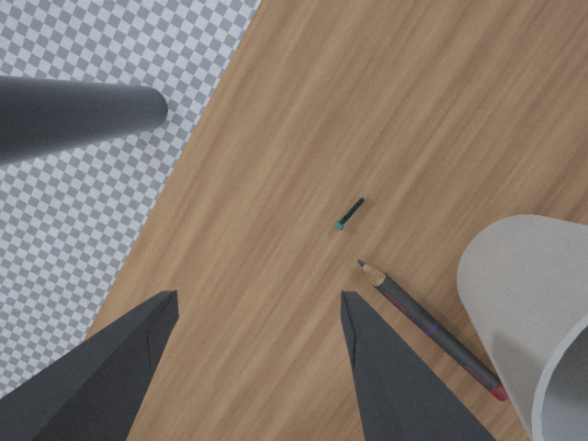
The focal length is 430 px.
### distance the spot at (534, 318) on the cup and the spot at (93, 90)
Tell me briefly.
~23.8 inches

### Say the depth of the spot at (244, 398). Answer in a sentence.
The camera is 9.6 inches from the spot at (244, 398).

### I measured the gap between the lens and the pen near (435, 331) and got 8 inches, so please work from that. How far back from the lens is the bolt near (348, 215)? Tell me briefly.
7.6 inches.

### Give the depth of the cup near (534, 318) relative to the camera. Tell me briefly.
5.1 inches.

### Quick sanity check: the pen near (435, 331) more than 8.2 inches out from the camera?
Nope

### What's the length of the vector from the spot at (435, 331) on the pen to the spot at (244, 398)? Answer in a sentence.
I get 4 inches.

